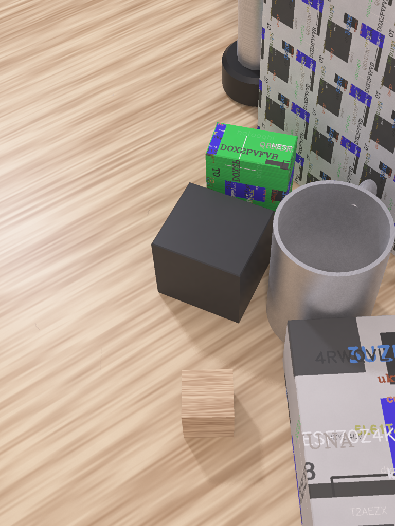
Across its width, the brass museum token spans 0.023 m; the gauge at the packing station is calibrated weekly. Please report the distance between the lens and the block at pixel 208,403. 0.498 m
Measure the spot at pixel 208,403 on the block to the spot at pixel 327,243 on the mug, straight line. 0.157 m
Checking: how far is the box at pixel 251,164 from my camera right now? 0.549 m
